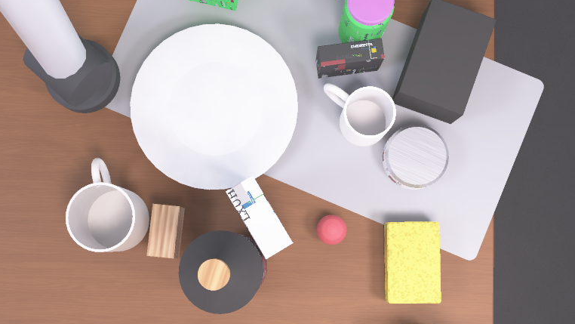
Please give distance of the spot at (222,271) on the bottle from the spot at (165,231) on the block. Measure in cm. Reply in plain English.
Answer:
As the crow flies, the spot at (222,271) on the bottle to the spot at (165,231) on the block is 27.9 centimeters.
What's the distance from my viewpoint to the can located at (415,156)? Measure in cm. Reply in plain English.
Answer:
The camera sees the can located at (415,156) at a depth of 104.4 centimeters.
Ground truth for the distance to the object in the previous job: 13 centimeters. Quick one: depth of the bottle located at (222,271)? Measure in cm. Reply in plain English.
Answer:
Along the camera's viewing axis, the bottle located at (222,271) is 75.5 centimeters out.
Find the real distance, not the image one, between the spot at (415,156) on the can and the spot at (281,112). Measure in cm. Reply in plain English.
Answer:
The Euclidean distance from the spot at (415,156) on the can to the spot at (281,112) measures 18.9 centimeters.
